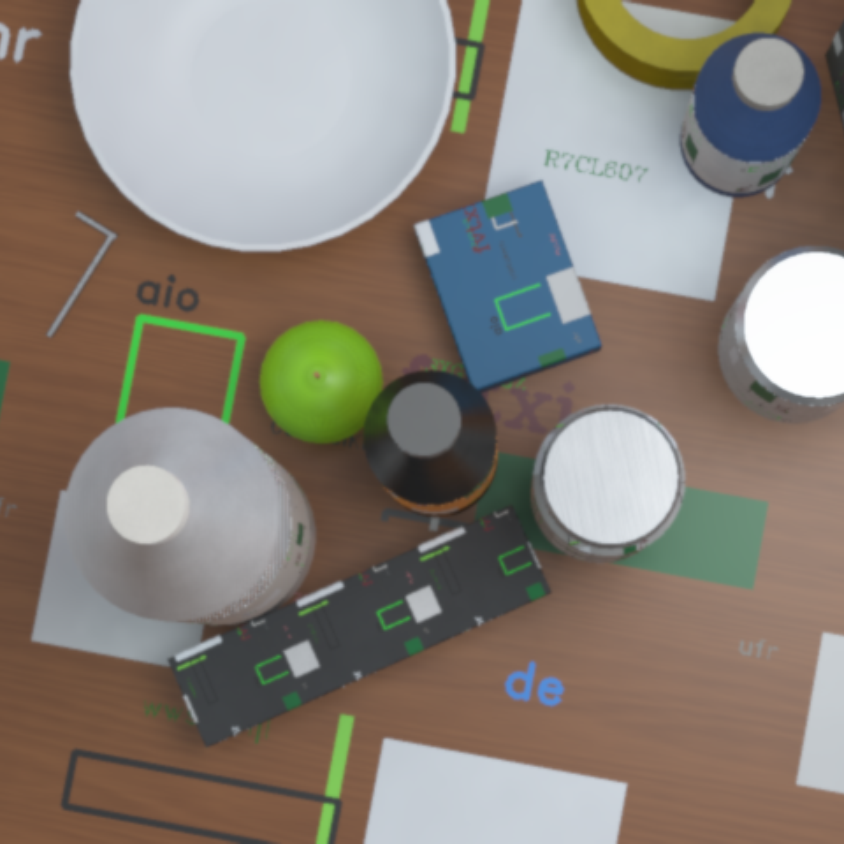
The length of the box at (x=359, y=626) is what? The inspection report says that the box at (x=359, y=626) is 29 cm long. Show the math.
Physical size ≈ 29.0 cm (from the question)
So the length is 29.0 cm.
